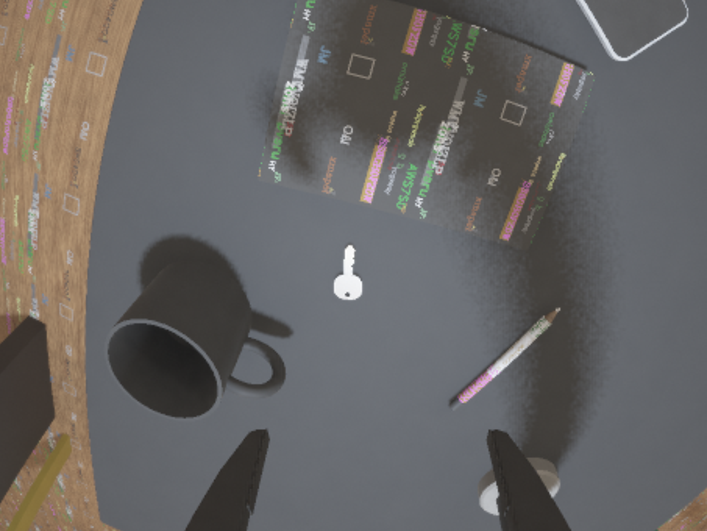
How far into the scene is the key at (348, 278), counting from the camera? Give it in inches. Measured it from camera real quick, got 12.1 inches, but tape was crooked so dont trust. Roughly 11.9 inches from the viewpoint.
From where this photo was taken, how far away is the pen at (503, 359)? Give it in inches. Looks like 12.7 inches.
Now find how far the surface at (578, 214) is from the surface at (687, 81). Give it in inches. 5.1 inches or so.
